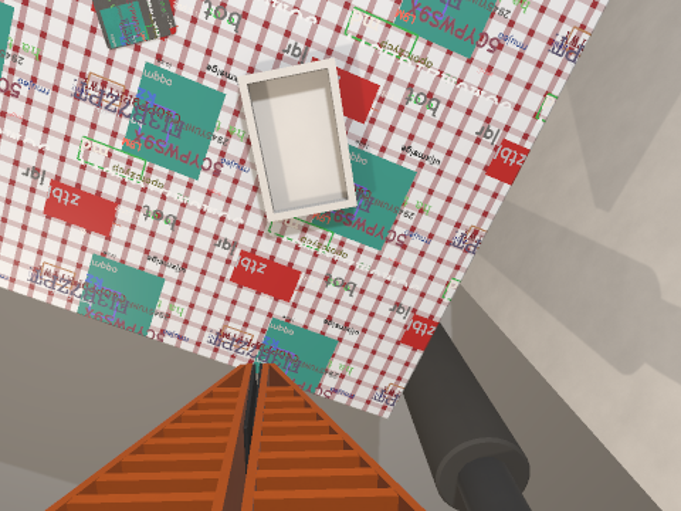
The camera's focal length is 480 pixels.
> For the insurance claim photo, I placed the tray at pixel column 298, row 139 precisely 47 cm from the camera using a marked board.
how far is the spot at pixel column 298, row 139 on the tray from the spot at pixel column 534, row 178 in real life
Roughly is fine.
~104 cm.
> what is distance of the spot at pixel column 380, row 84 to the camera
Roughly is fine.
~46 cm.
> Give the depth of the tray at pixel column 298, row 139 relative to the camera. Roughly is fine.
47 cm.
